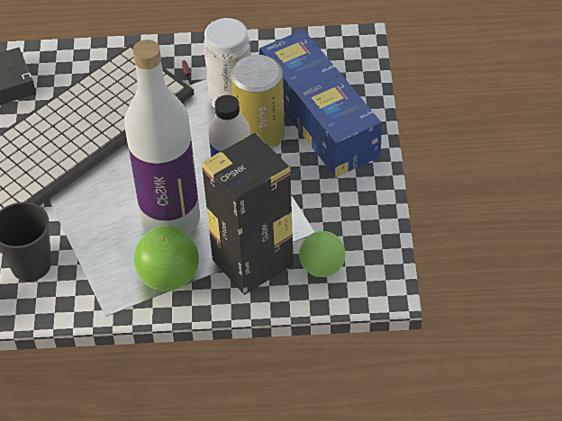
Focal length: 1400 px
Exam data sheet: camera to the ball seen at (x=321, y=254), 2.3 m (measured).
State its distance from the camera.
2.3 m
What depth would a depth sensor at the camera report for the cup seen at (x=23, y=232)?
2.37 m
